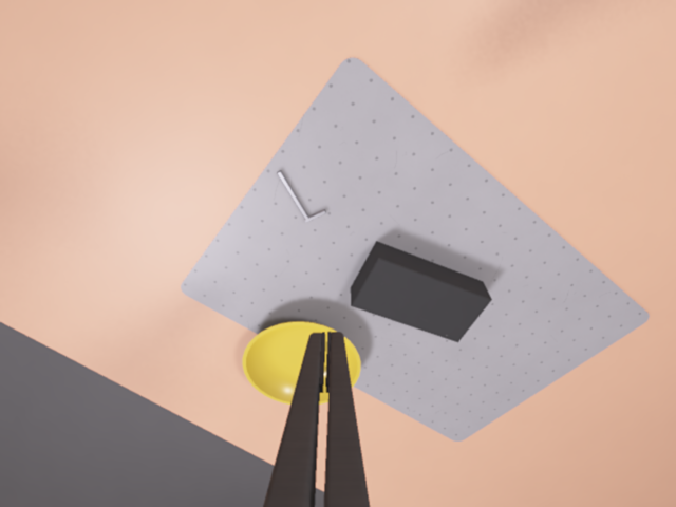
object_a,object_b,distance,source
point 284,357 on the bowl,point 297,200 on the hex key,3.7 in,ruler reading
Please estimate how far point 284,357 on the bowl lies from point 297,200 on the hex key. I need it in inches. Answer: 3.7 in
